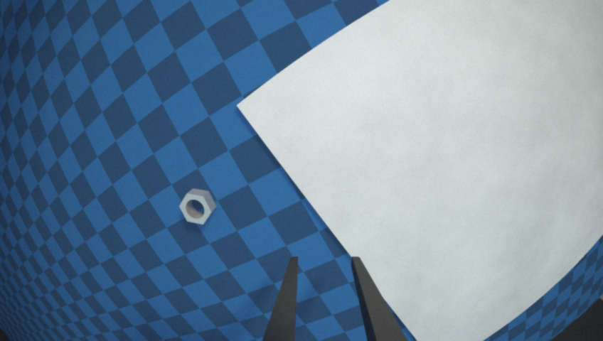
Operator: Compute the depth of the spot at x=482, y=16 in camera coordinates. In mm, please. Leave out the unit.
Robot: 109
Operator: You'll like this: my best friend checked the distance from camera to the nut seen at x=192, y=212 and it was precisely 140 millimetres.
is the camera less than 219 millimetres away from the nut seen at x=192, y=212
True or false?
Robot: True
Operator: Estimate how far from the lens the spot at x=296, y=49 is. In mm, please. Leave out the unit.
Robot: 121
